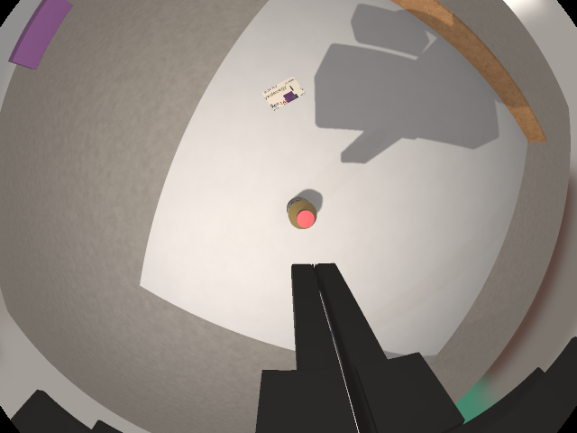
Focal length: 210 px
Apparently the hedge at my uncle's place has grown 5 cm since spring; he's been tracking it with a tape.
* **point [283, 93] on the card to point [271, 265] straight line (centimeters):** 40.4
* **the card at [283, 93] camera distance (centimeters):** 43.2
